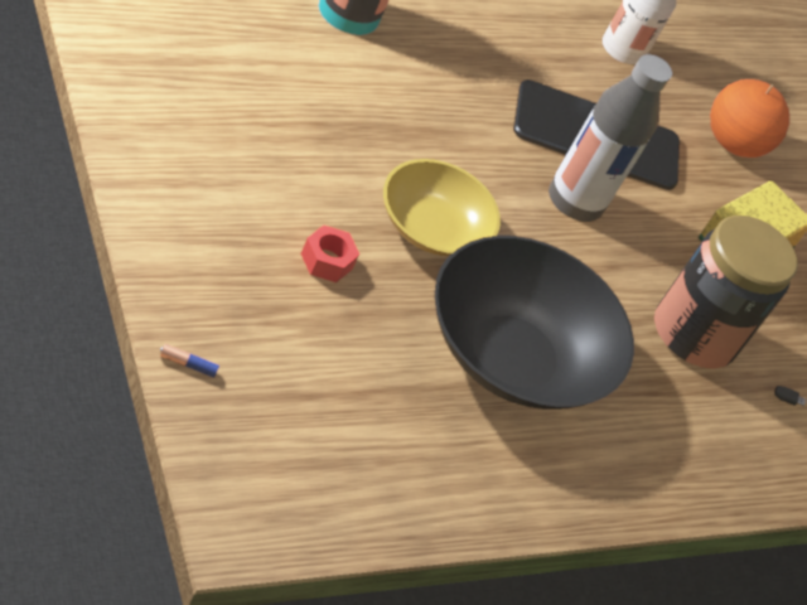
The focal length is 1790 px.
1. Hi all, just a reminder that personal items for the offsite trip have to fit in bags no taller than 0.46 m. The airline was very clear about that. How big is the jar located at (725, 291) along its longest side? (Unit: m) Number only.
0.13
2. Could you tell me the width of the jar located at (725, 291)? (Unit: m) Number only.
0.08
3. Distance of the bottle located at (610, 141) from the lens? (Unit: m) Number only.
1.51
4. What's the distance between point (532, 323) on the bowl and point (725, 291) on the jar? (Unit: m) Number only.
0.16
